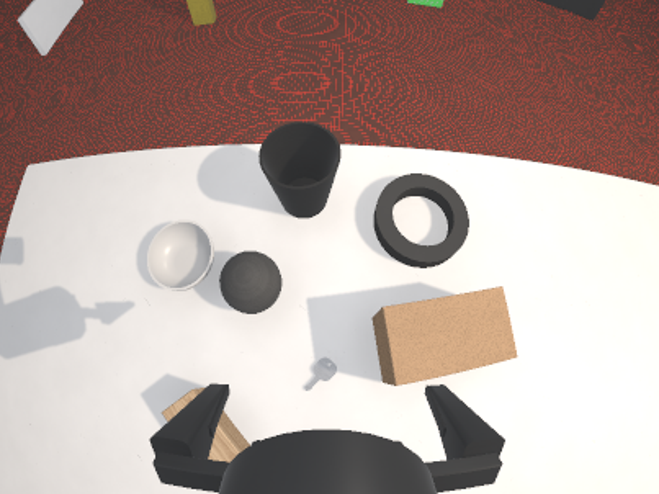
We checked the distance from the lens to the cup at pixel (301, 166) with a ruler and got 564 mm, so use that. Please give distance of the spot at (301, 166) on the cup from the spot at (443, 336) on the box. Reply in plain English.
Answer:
The 3D distance between the spot at (301, 166) on the cup and the spot at (443, 336) on the box comes to 341 mm.
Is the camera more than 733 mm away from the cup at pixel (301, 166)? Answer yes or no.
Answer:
No.
